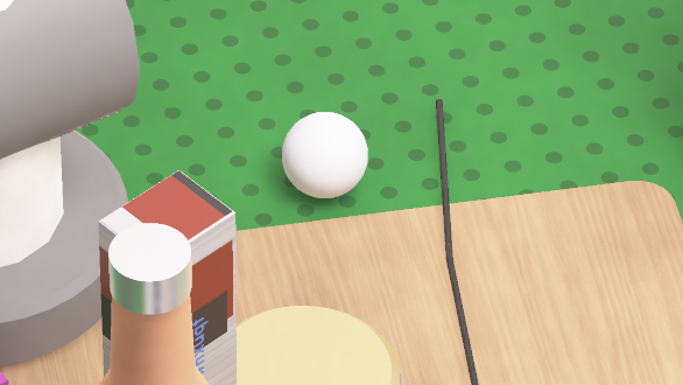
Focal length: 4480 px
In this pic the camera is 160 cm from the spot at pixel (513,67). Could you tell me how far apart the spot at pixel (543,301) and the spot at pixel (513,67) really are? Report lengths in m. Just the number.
0.12

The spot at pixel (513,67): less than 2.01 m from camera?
Yes

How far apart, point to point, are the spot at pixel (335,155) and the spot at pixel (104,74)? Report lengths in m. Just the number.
0.12

